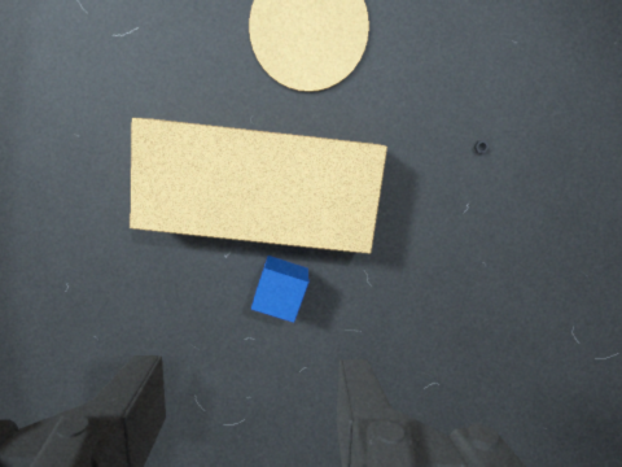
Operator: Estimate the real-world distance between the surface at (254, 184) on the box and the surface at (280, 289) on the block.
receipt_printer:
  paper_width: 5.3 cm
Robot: ~9 cm.
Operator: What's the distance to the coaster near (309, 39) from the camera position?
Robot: ~34.5 cm.
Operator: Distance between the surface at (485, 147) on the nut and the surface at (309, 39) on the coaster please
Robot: ~17.1 cm.
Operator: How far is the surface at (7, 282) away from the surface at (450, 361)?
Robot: ~42.2 cm.
